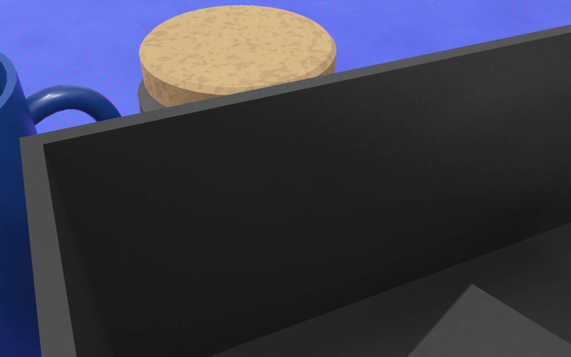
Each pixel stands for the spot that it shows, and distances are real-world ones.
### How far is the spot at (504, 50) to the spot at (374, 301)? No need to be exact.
about 5 in

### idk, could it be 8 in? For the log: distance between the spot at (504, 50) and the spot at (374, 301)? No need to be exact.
about 5 in

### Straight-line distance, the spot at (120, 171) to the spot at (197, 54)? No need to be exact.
about 3 in

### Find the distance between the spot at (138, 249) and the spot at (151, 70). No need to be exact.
about 3 in

